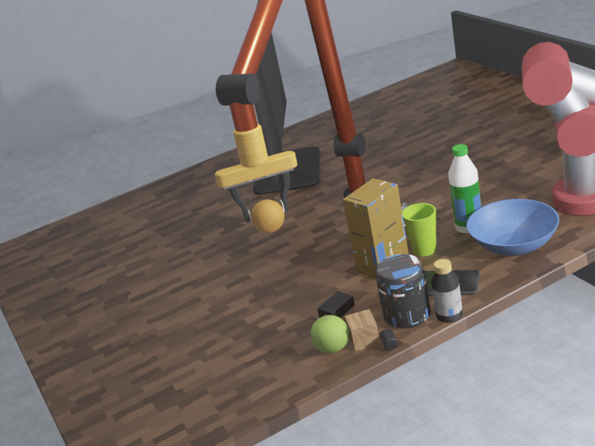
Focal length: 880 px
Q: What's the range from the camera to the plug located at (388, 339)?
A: ~1.57 metres
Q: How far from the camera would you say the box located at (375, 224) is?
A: ~1.72 metres
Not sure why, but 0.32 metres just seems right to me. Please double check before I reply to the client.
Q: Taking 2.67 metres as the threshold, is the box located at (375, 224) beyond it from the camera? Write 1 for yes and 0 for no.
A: 0
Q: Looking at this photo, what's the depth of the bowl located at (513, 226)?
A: ~1.84 metres
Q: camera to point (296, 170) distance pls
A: ~2.27 metres
